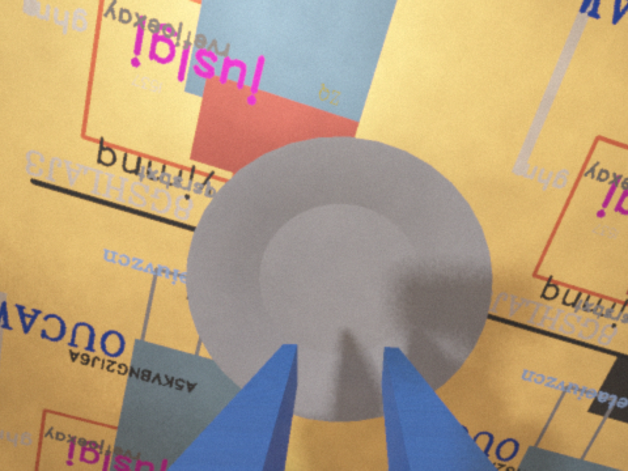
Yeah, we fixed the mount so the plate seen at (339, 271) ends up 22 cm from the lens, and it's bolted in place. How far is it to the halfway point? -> 11 cm
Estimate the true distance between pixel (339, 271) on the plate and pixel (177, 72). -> About 12.6 cm
